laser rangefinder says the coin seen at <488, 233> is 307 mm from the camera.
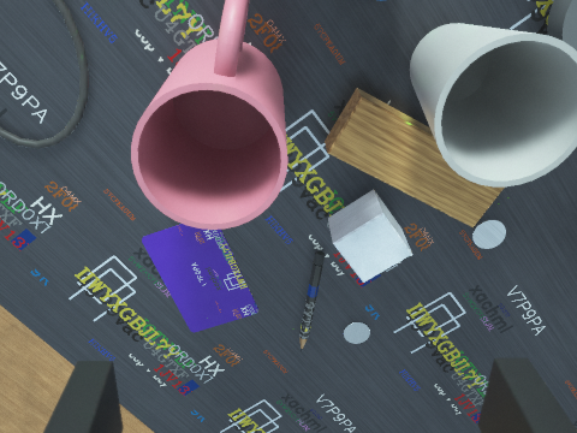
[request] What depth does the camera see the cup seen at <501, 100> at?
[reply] 249 mm.
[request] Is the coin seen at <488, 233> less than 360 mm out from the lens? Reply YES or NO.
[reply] YES.
